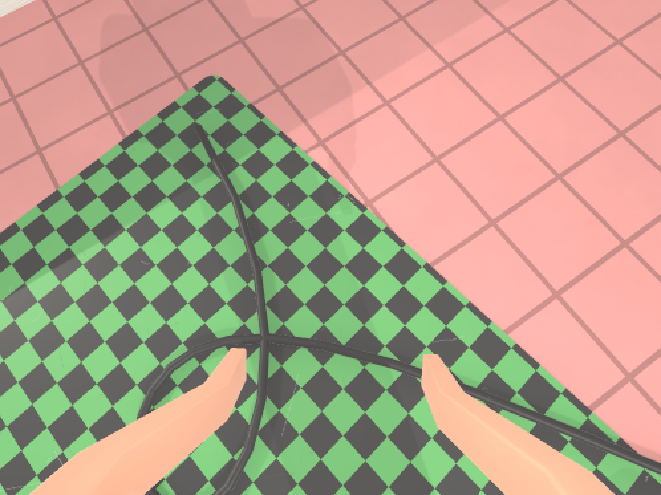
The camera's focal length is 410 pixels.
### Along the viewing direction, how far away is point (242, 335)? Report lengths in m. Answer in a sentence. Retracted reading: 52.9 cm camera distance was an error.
I'd estimate 0.241 m.

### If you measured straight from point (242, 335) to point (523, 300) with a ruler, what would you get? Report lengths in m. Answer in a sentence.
I'd say 0.17 m.

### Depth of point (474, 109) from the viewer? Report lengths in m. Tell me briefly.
Estimated at 0.289 m.

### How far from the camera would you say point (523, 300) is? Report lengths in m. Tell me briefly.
0.246 m, roughly.

